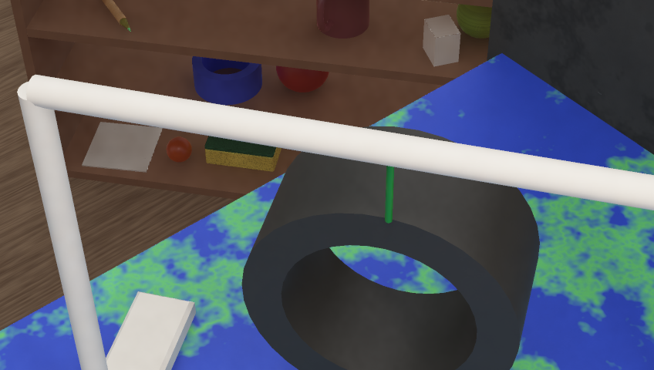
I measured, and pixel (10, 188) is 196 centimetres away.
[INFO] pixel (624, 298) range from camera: 62 centimetres
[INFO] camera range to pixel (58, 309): 62 centimetres
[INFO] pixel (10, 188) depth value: 196 centimetres
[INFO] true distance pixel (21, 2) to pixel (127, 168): 33 centimetres
